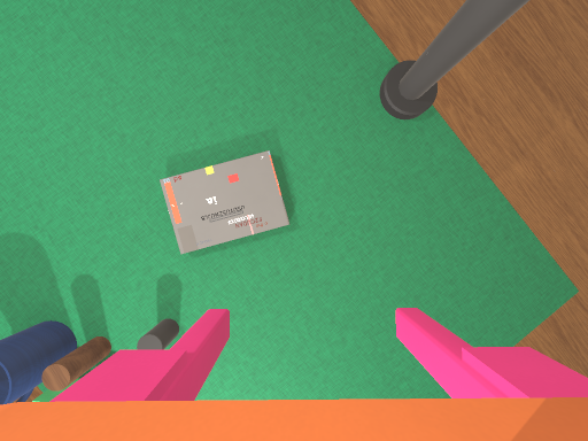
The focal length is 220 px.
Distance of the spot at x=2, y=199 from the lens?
around 367 mm
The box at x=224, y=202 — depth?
around 355 mm
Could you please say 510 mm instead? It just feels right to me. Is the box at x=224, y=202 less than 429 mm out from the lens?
yes
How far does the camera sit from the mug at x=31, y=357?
around 312 mm
